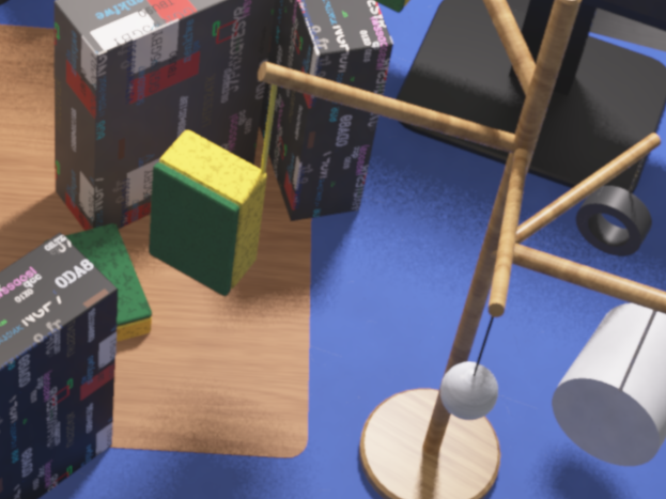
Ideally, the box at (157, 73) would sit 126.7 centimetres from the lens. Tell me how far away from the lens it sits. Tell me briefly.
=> Close to 144.9 centimetres.
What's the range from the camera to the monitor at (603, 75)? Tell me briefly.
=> Estimated at 172.5 centimetres.
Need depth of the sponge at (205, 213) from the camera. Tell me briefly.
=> Approximately 118 centimetres.
